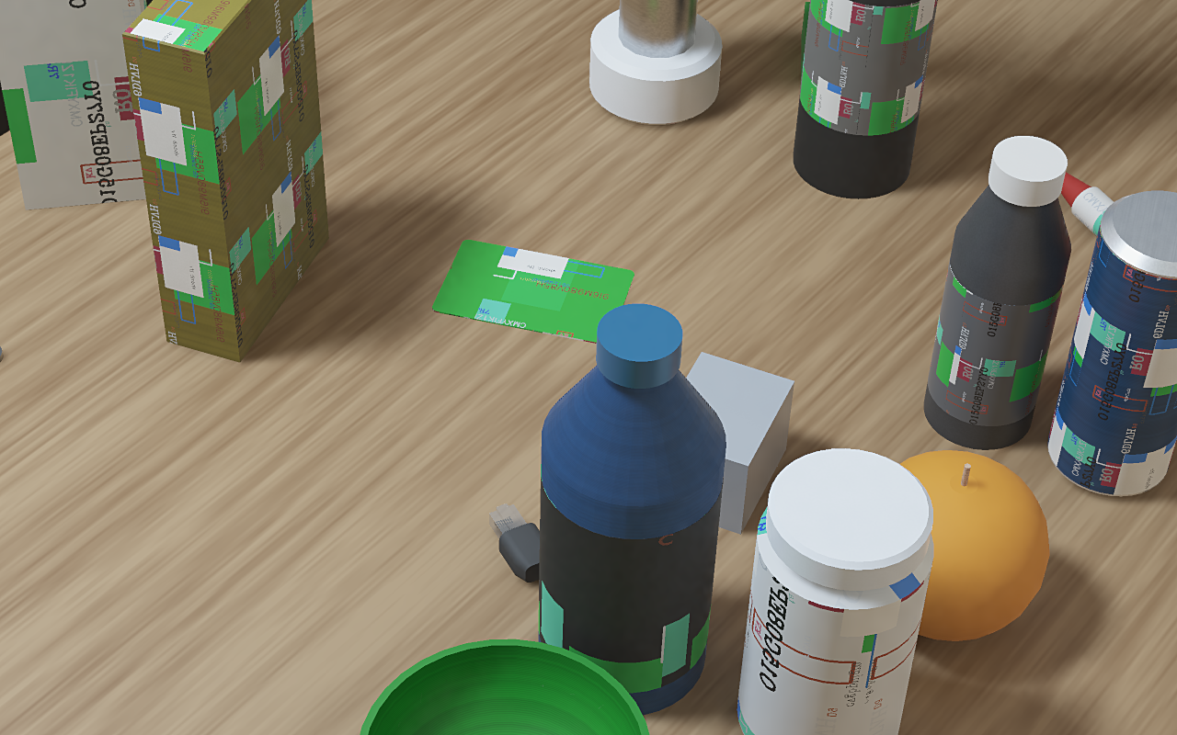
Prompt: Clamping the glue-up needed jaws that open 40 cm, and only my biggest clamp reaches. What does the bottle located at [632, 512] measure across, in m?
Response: around 0.066 meters

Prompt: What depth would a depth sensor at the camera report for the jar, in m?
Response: around 0.769 meters

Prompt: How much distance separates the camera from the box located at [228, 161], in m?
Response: around 0.934 meters

